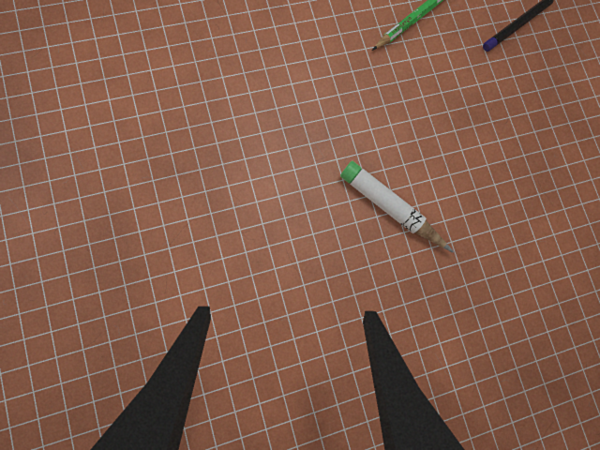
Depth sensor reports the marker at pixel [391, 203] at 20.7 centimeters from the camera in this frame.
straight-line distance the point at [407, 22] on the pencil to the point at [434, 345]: 19.9 centimeters
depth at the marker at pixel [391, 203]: 20.7 centimeters
